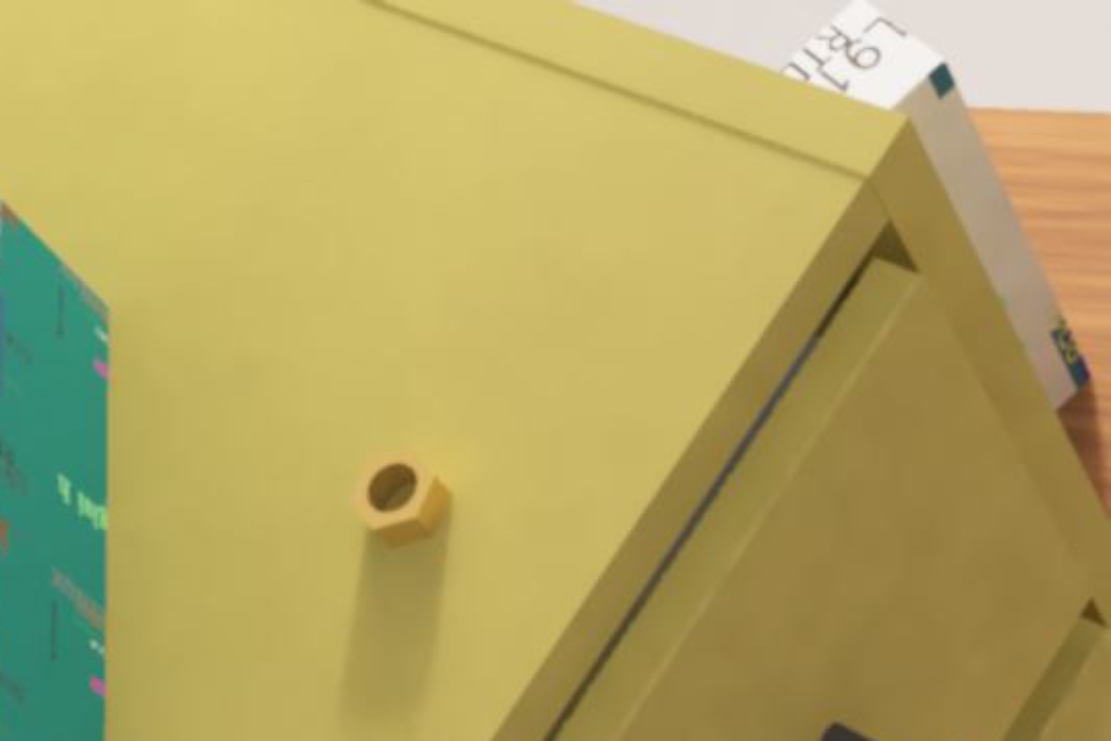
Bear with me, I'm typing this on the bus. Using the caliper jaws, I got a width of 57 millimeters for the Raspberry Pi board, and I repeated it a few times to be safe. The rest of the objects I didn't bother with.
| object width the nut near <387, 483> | 20 millimeters. |
